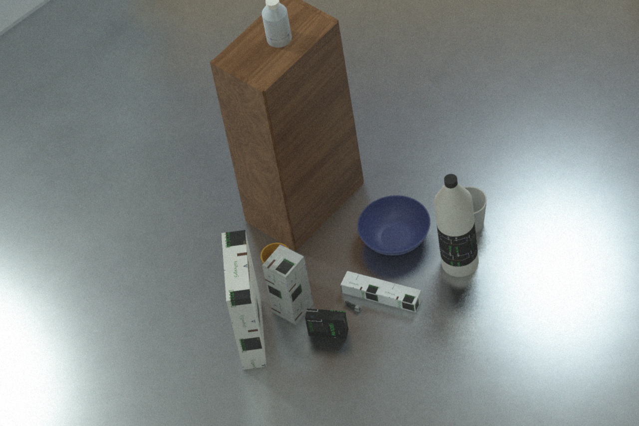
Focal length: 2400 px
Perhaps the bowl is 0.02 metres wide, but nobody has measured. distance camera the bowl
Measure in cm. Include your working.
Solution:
Actual span ≈ 17.3 cm
Opposite edges: (357, 225), (430, 225)
Apparent span = 430 − 357 = 73 px
Distance from the camera = focal length × actual span / apparent span = 2400 × 17.3 / 73 = 568.8 cm
